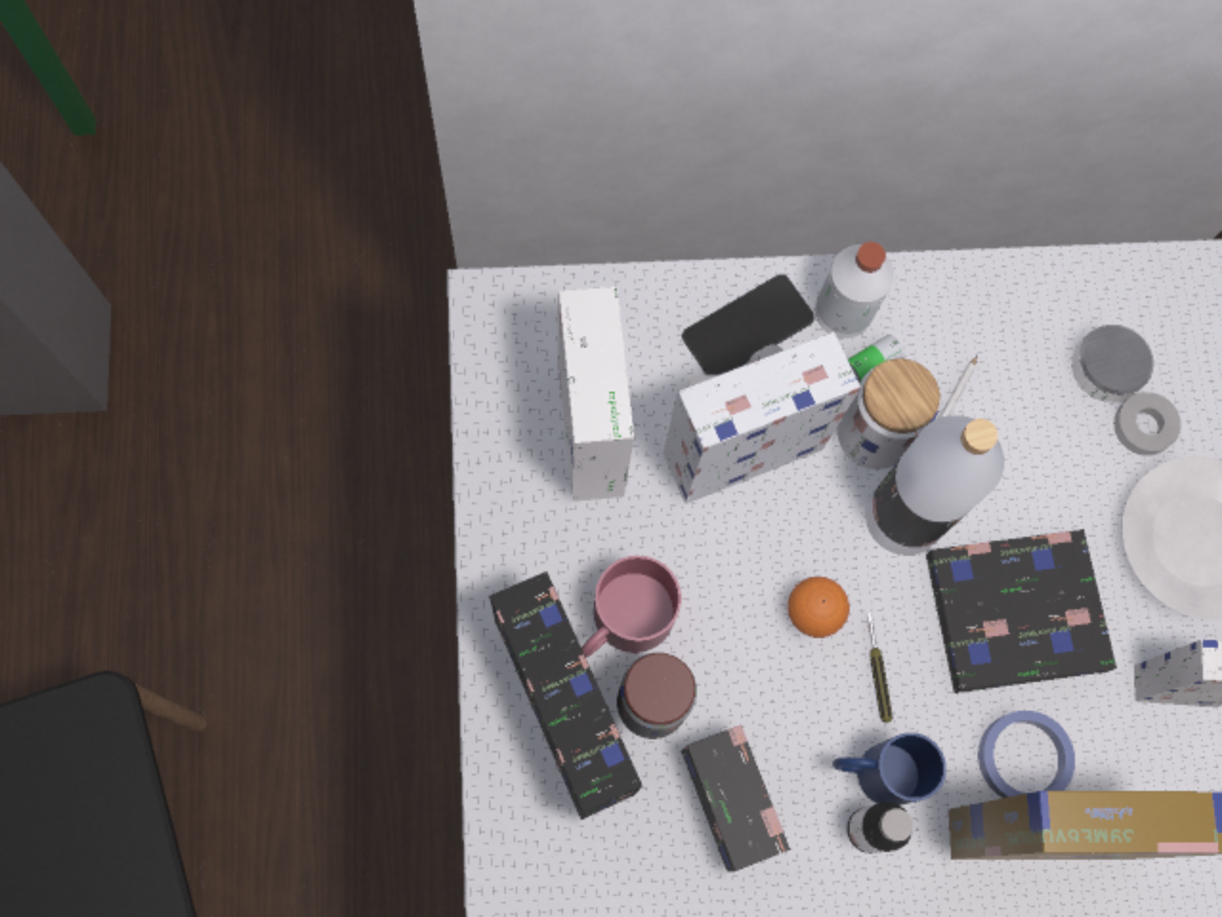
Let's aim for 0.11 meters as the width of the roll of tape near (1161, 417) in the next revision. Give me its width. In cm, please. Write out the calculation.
Distance from the camera ≈ 165.3 cm
Edges: (1125, 402), (1170, 446)
Apparent size = √((1170 − 1125)² + (446 − 402)²) = 63 px
Focal length ≈ 1460 px
Real size = distance from the camera × apparent size / focal length = 165.3 × 63 / 1460 = 7.1 cm
